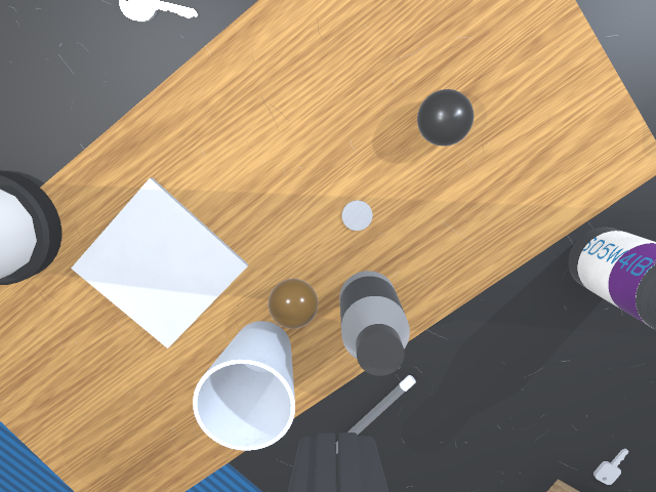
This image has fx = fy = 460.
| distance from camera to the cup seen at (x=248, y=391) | 37 centimeters |
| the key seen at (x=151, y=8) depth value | 33 centimeters |
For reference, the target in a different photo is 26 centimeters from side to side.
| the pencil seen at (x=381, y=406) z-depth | 40 centimeters |
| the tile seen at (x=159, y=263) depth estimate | 37 centimeters |
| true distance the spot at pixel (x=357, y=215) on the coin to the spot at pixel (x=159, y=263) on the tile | 17 centimeters |
